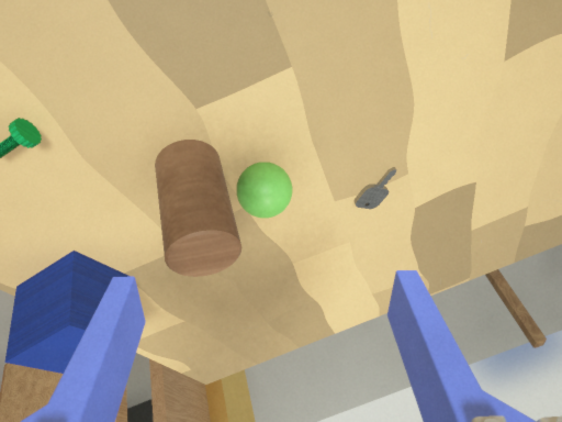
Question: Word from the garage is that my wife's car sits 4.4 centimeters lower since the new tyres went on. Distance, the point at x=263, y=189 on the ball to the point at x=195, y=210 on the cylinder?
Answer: 5.3 centimeters

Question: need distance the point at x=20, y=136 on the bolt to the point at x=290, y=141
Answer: 14.3 centimeters

